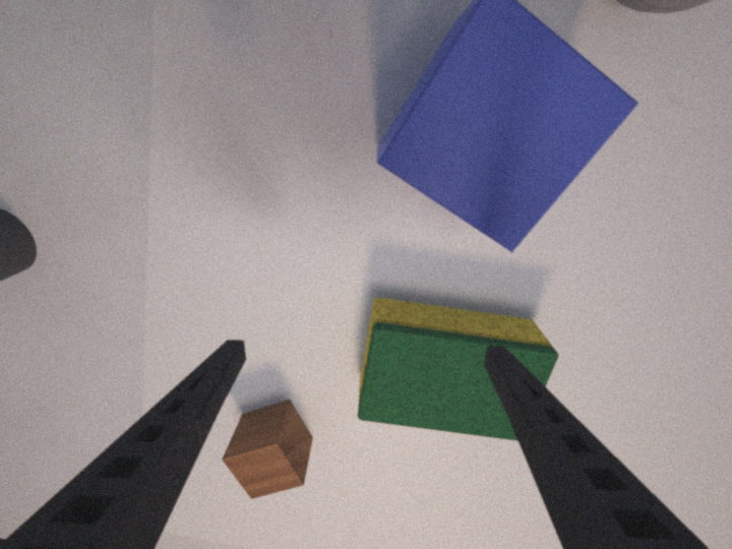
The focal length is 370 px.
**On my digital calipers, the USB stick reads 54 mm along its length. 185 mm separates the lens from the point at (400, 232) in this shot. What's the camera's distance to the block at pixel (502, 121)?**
112 mm

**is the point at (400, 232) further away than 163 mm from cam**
yes

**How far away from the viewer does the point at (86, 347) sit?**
218 mm

